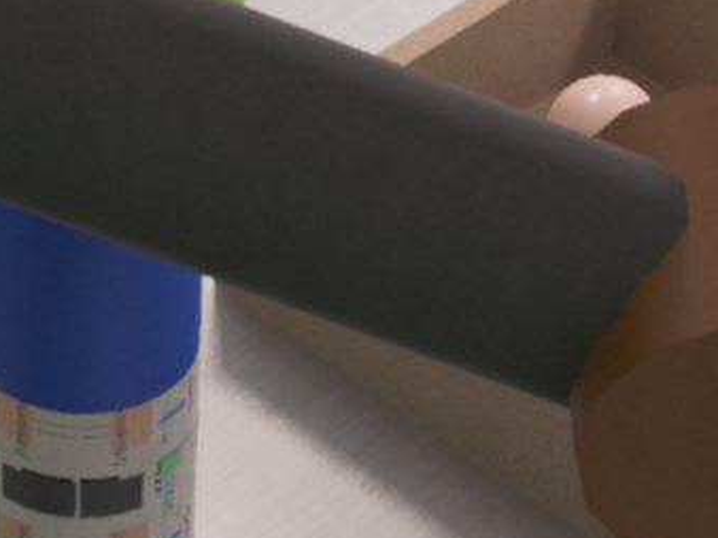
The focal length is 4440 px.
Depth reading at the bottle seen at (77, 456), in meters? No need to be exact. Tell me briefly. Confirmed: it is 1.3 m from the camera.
1.3 m from the camera.

